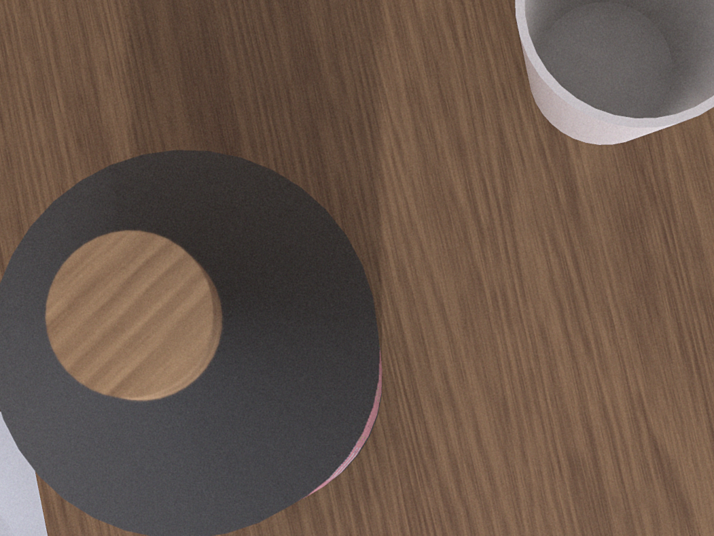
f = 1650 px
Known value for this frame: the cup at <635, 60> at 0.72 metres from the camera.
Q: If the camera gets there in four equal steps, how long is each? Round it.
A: 0.18 metres
